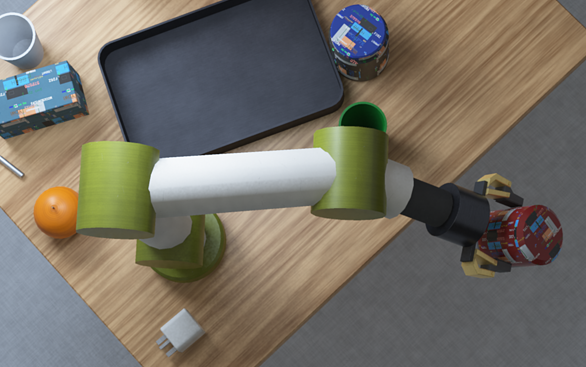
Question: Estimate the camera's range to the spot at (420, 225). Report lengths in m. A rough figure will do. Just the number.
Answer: 2.6

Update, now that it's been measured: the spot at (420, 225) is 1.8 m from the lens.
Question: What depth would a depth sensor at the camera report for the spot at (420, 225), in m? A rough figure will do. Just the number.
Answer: 1.8

